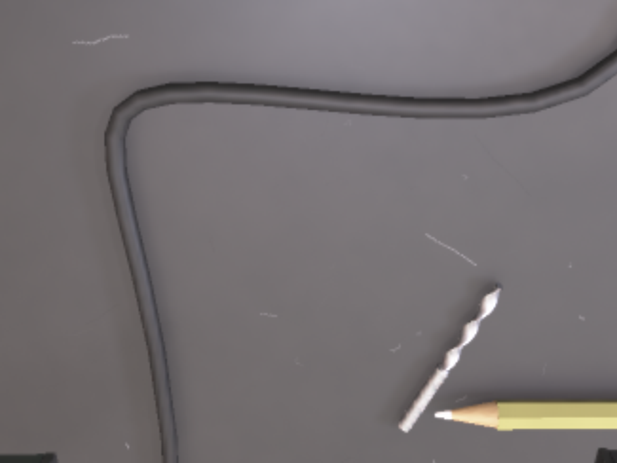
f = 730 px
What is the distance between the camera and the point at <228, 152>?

approx. 8.1 inches

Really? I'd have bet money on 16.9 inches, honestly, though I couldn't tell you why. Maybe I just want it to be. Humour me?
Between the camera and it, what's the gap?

approx. 8.1 inches

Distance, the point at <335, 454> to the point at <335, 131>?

approx. 4.8 inches

